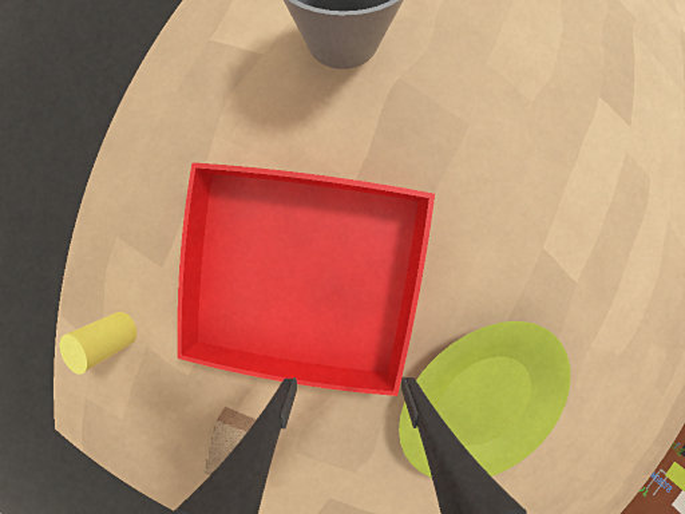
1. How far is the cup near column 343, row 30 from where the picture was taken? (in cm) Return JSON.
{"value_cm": 15.9}
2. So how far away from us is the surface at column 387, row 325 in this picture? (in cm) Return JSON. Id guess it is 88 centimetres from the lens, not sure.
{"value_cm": 24.9}
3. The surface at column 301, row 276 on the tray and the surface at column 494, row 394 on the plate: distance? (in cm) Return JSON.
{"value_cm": 20.6}
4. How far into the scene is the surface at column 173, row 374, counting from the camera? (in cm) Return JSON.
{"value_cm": 25.7}
